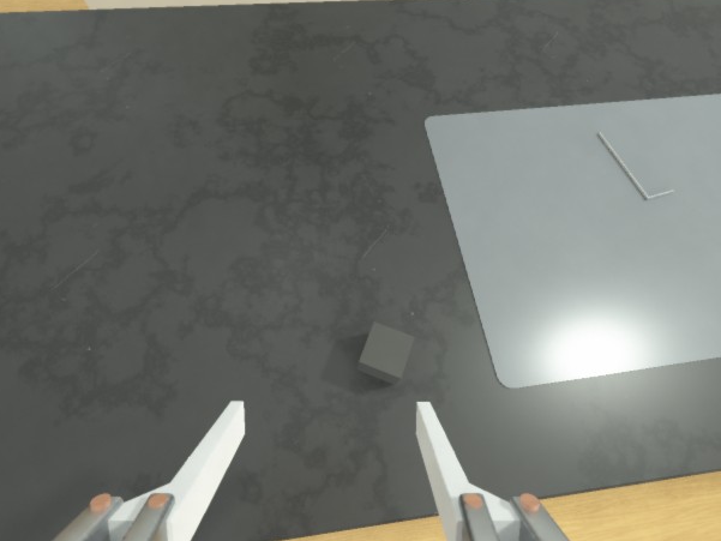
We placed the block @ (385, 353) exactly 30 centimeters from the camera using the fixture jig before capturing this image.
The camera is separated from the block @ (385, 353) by 30 centimeters.
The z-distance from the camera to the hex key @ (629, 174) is 43 centimeters.
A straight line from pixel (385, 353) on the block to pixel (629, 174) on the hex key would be 35.6 centimeters long.
